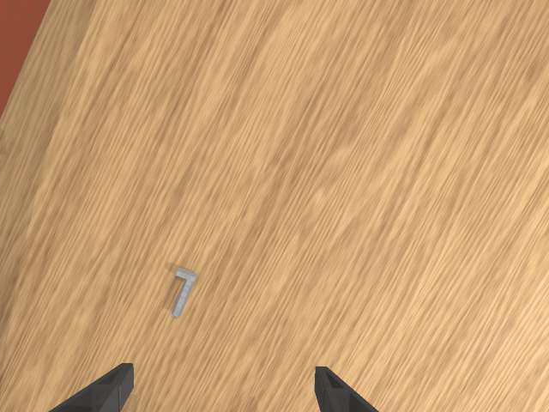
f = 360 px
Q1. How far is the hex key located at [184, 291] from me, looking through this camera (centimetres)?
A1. About 27.9 cm.

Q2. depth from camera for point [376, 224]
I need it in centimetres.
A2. About 29.2 cm from the camera.

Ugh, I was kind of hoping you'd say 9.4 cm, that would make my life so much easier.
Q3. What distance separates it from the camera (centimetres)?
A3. Its depth is about 29.2 cm.

